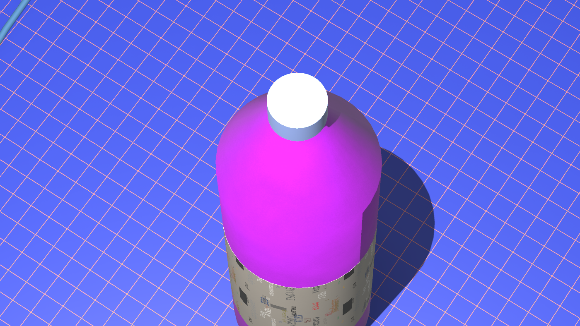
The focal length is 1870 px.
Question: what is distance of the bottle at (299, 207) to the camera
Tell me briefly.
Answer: Estimated at 37.7 inches.

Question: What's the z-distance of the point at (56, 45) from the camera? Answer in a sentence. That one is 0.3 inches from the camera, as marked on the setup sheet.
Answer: That 0.3 inches doesn't fit this picture. I'd estimate 50.2 inches.

